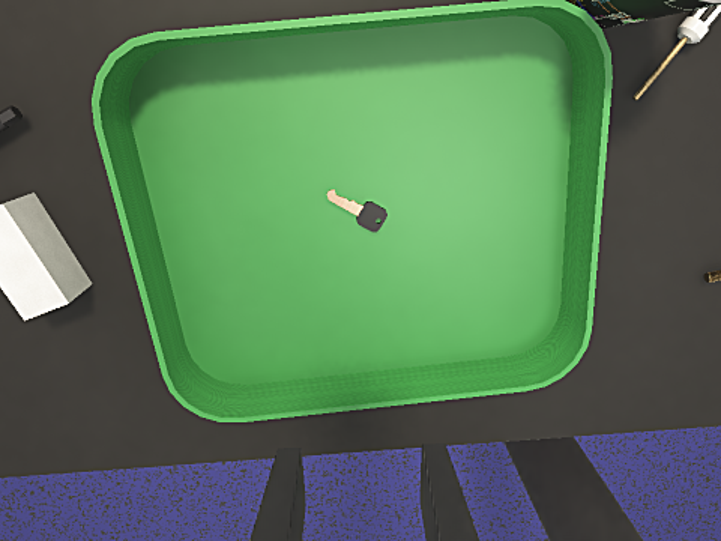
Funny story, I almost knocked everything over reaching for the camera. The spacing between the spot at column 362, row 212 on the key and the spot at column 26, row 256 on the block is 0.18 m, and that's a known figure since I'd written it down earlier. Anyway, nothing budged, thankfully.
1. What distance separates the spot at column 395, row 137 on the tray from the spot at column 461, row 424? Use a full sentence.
The Euclidean distance from the spot at column 395, row 137 on the tray to the spot at column 461, row 424 measures 0.203 m.
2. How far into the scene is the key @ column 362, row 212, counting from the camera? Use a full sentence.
Seen from the camera, the key @ column 362, row 212 lies at a depth of 0.286 m.
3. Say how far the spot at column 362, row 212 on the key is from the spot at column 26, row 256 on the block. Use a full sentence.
The straight-line distance between the spot at column 362, row 212 on the key and the spot at column 26, row 256 on the block is 0.18 m.
